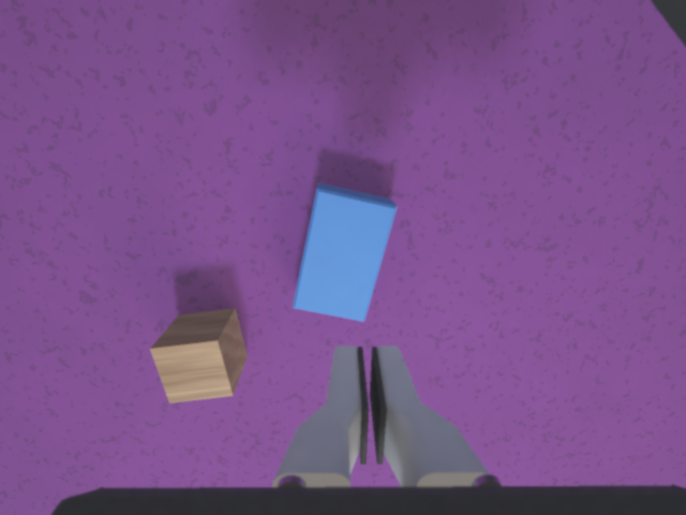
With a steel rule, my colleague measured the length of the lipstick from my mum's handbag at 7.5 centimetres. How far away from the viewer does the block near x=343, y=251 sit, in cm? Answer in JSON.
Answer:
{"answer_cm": 17}
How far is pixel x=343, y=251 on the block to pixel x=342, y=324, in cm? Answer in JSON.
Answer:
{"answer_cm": 5.6}
